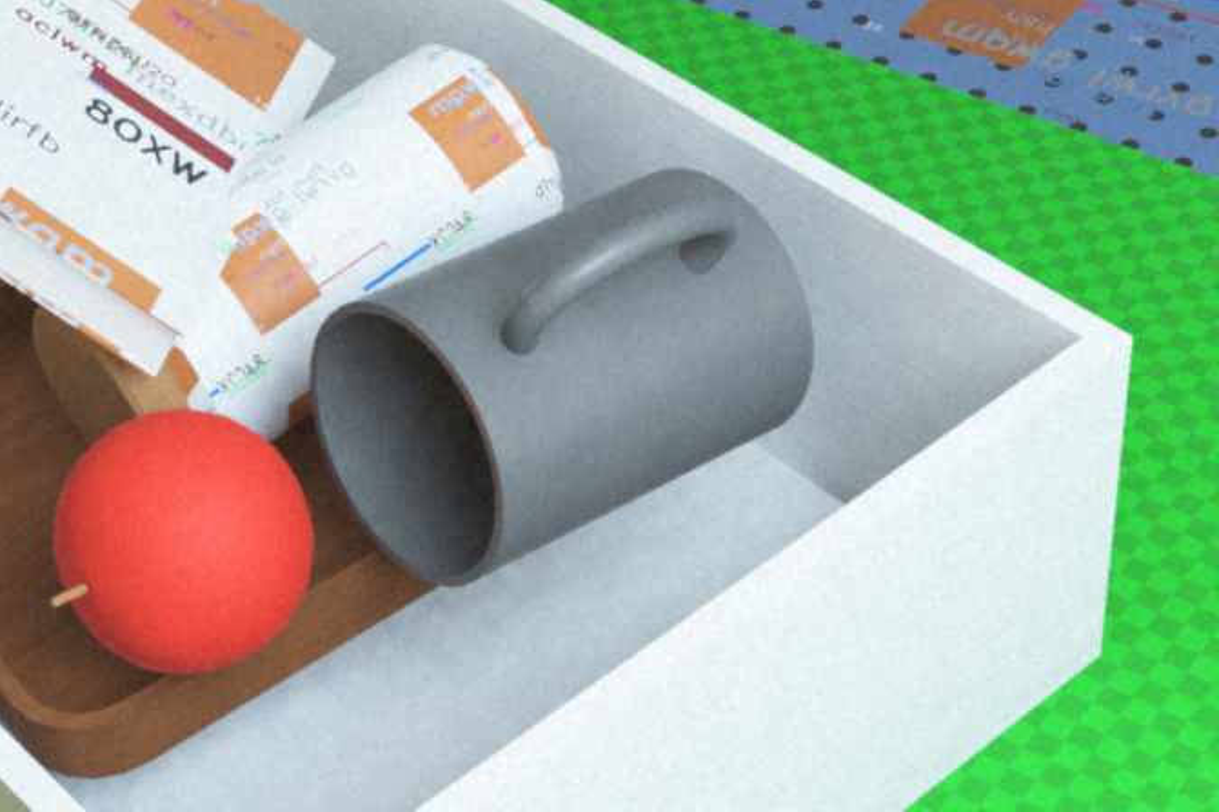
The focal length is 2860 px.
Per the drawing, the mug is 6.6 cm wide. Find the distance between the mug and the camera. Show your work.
Physical size ≈ 6.6 cm, as given
Edges: (498, 239), (629, 502)
Size in the image = sqrt((629 - 498)^2 + (502 - 239)^2) = 294 px
Depth = focal length * physical size / size in the image = 2860 * 6.6 / 294 = 64.2 cm
